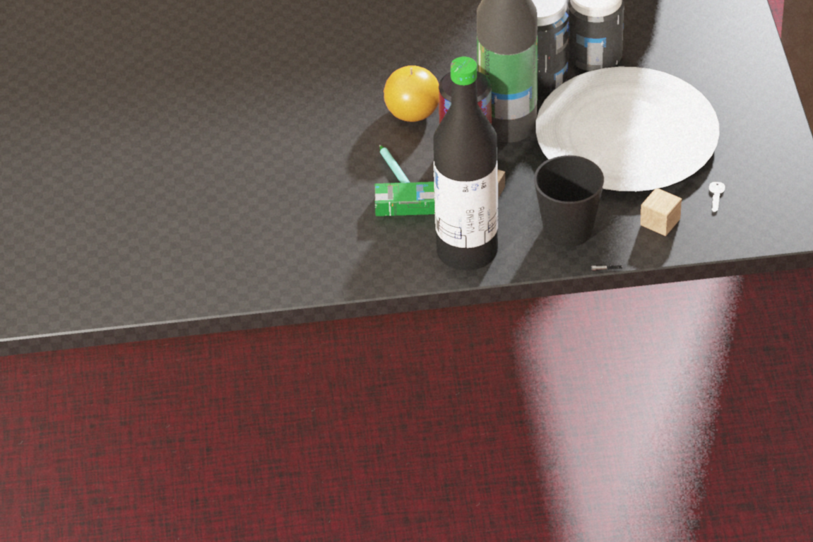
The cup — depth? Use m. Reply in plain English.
Roughly 3.46 m.

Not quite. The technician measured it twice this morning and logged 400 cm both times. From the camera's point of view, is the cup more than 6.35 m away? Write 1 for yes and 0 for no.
0

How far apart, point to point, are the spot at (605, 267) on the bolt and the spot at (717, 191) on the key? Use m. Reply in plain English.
I get 0.23 m.

